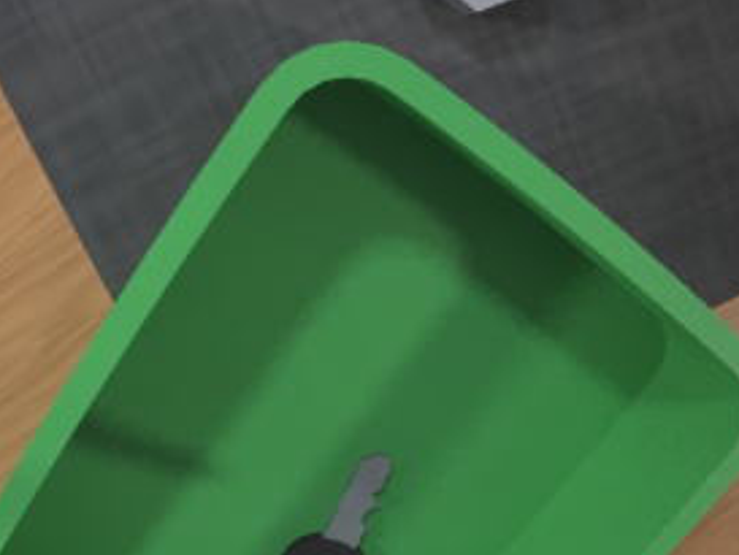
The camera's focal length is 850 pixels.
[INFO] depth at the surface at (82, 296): 185 mm
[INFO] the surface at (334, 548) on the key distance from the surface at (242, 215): 84 mm
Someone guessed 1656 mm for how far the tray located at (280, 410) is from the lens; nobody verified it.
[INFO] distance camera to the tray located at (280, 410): 193 mm
